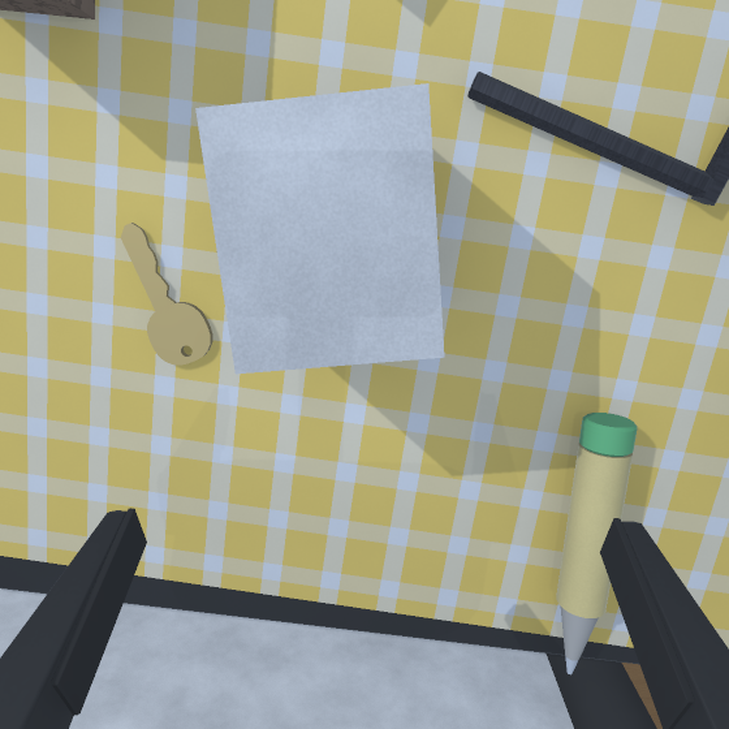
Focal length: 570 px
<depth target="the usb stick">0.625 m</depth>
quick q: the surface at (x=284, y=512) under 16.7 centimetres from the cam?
nope
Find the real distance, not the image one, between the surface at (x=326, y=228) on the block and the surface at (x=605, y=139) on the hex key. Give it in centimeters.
10.1
